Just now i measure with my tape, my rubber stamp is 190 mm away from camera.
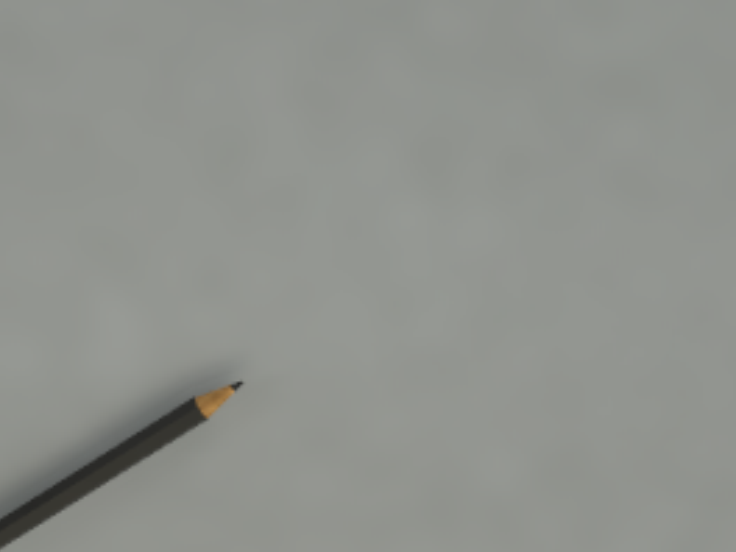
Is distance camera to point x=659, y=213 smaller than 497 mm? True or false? True
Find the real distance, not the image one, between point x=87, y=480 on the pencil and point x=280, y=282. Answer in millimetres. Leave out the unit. 80
